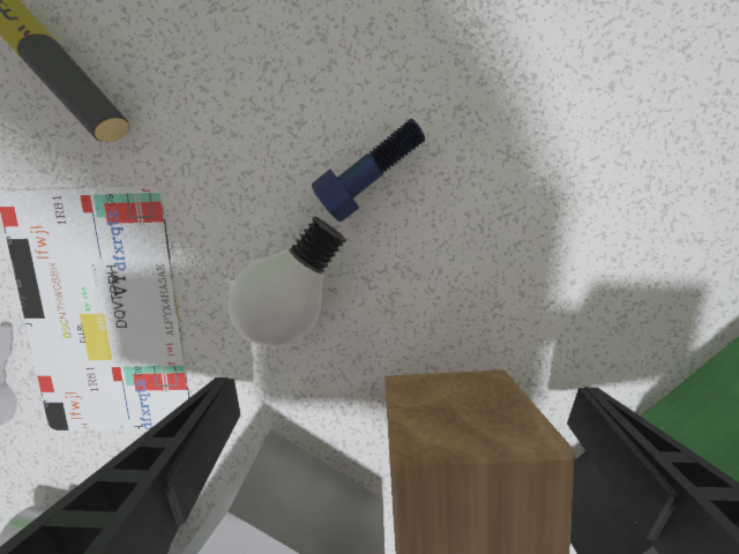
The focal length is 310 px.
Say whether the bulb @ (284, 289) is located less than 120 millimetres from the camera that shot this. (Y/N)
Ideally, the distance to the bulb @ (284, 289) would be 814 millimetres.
Y

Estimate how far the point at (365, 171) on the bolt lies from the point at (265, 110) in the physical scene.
The distance is about 38 millimetres.

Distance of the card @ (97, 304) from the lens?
That's 107 millimetres.

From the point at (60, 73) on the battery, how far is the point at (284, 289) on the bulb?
Approximately 87 millimetres.

